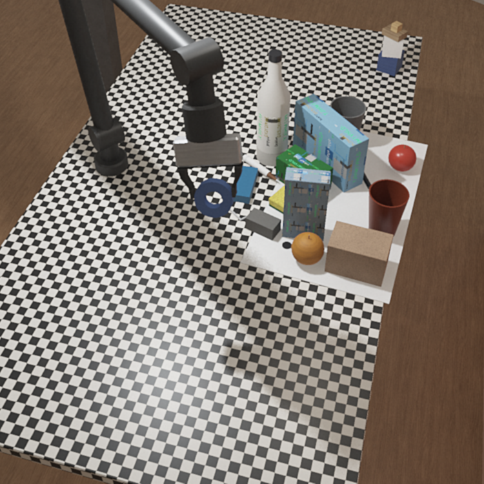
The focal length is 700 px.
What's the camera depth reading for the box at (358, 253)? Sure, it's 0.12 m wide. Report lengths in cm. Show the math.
Actual span = 12.0 cm, as given
Opposite edges: (328, 245), (387, 261)
Span in the image = √((387 − 328)² + (261 − 245)²) = 61 px
Depth = focal length × actual span ÷ span in the image = 700 × 12.0 ÷ 61 = 137.7 cm
